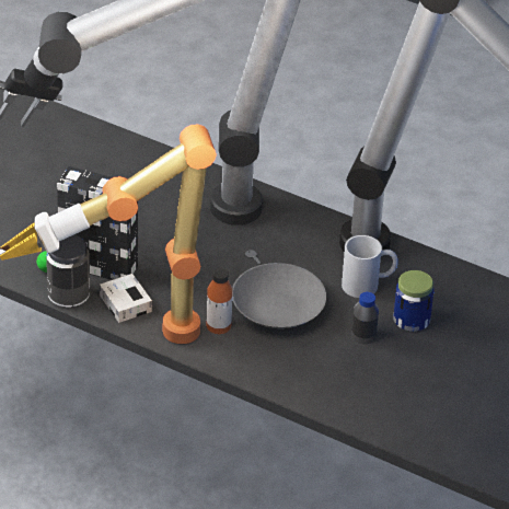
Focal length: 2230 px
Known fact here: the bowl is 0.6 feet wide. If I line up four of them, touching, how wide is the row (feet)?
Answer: 2.4 feet
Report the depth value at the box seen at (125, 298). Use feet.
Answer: 14.3 feet
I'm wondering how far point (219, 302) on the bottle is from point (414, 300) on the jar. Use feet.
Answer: 1.2 feet
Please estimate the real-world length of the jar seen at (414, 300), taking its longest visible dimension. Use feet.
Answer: 0.4 feet
